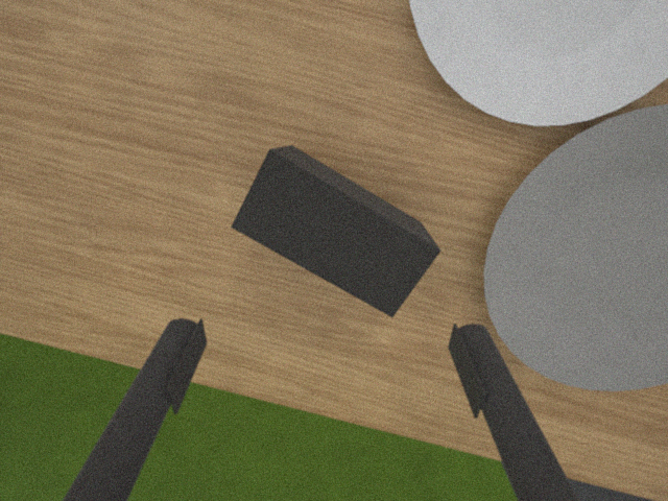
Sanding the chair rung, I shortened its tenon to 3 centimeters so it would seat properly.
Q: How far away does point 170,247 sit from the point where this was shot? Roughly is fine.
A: roughly 26 centimeters
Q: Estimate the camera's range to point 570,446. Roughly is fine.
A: roughly 29 centimeters
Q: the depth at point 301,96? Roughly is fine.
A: roughly 22 centimeters
